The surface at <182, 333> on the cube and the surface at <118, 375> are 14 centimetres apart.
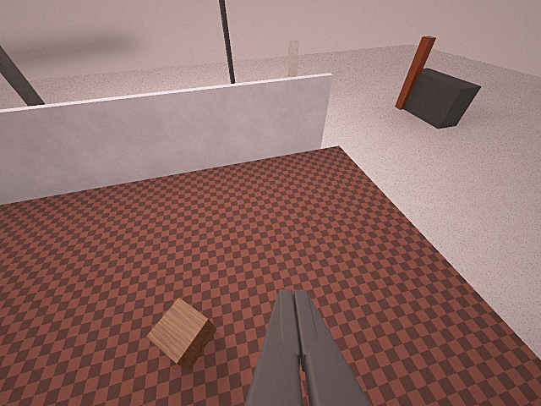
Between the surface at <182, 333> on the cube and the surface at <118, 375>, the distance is 14 centimetres.
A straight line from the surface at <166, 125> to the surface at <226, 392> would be 77.3 centimetres long.
